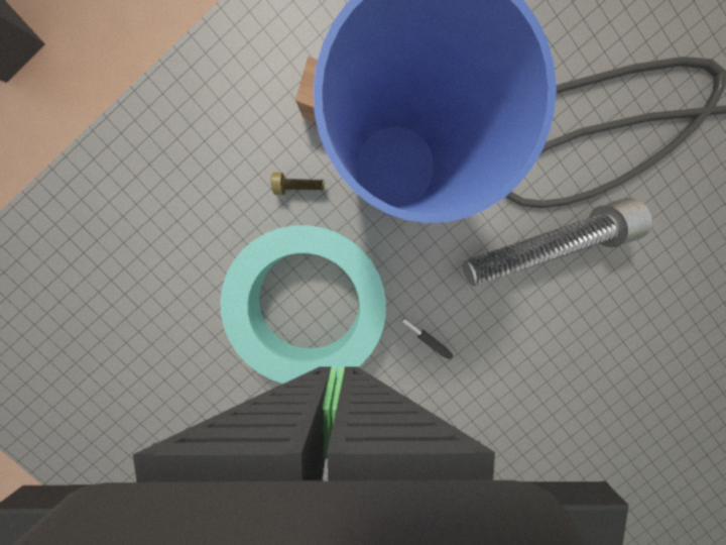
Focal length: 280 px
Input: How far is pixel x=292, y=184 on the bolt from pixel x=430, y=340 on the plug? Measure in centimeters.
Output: 15.1 cm.
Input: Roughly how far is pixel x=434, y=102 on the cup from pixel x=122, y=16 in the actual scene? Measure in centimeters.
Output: 107.7 cm.
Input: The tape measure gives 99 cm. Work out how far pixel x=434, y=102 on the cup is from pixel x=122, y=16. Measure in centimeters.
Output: 99 cm.
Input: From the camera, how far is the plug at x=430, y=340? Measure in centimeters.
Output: 19.6 cm.
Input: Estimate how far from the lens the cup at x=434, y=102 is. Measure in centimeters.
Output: 14.8 cm.
